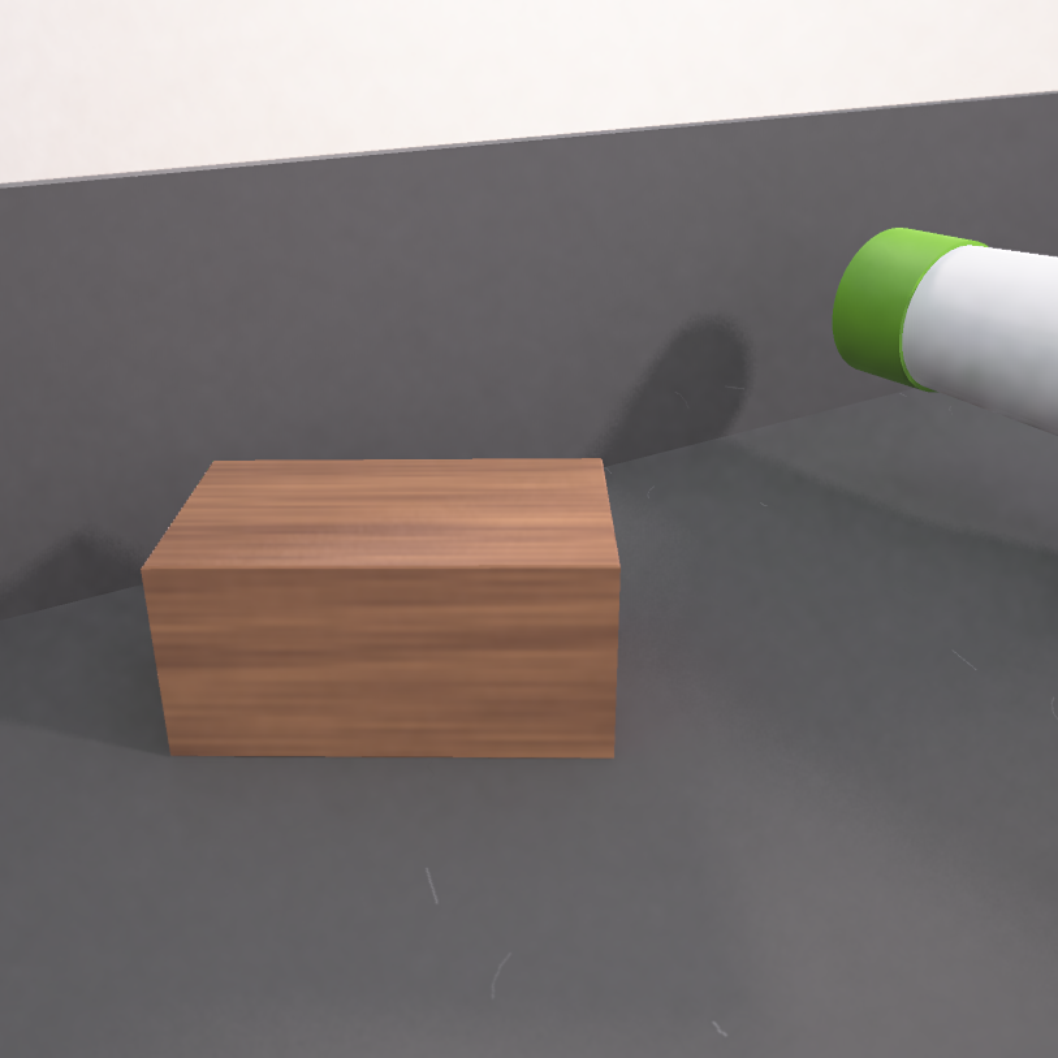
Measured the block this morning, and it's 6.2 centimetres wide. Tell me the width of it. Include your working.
Real size = 6.2 cm (as stated)
There's nothing to calculate: the width is 6.2 cm.
